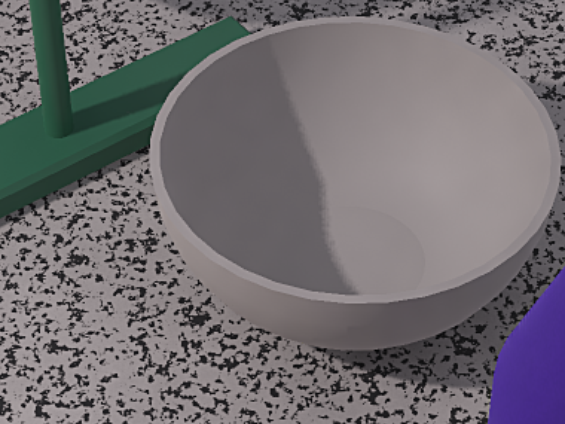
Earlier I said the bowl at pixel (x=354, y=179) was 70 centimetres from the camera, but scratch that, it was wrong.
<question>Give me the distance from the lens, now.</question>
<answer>61.1 centimetres</answer>
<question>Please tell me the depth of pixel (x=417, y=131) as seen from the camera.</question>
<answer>60.7 centimetres</answer>
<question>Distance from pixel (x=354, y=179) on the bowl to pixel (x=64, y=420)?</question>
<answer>12.7 centimetres</answer>
